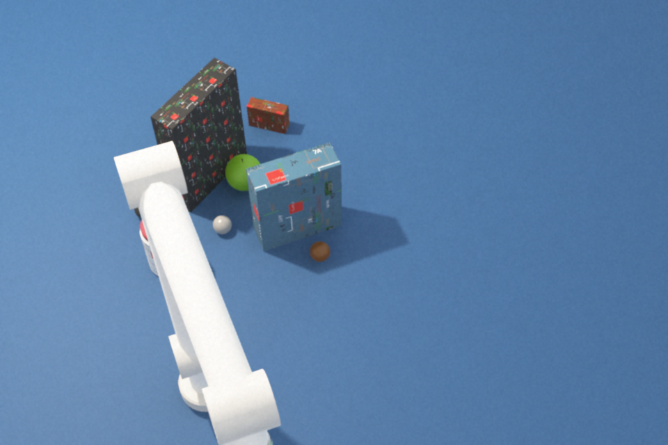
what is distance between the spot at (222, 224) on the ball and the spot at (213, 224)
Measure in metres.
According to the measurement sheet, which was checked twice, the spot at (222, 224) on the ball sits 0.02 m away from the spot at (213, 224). 0.02 m
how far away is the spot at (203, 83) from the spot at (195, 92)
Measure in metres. 0.03 m
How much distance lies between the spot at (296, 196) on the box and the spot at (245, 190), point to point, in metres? 0.21 m
